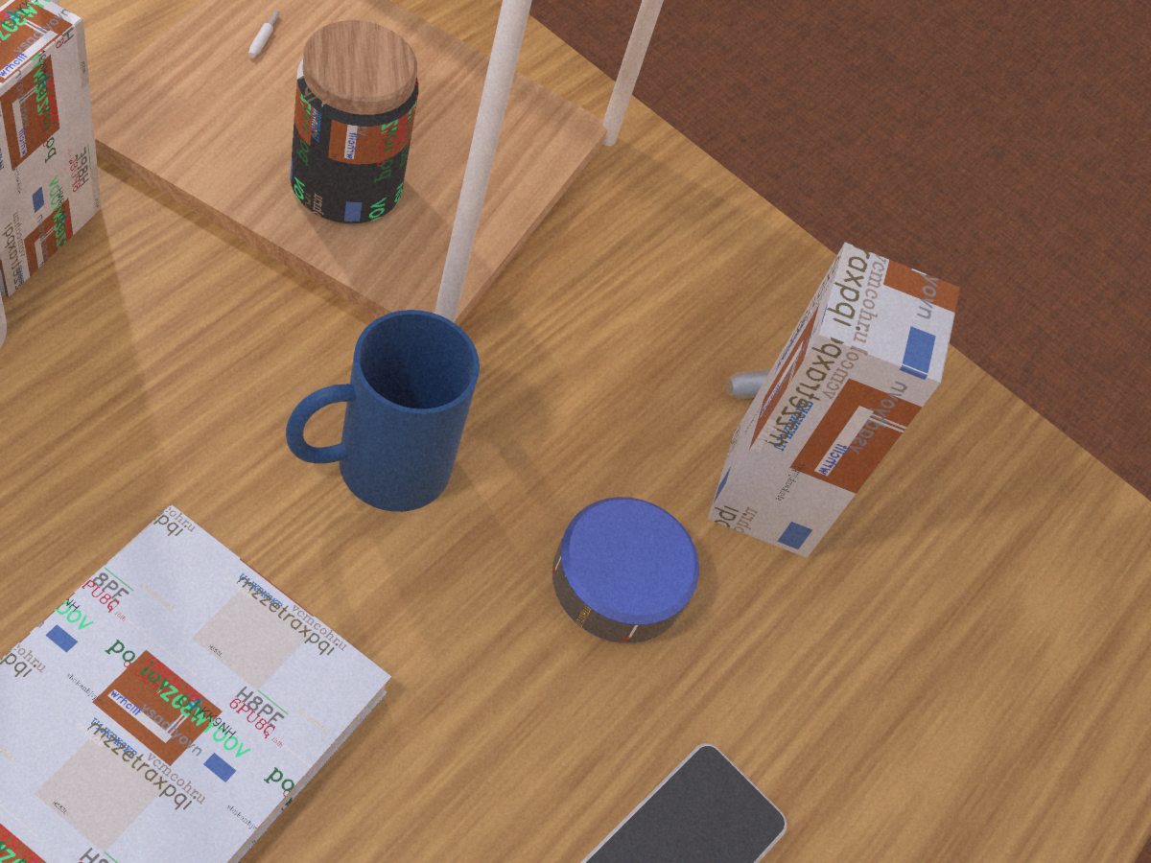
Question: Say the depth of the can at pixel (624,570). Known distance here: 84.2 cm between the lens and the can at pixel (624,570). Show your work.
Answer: Distance = 84.2 cm (your figure)
So the depth is 84.2 cm.
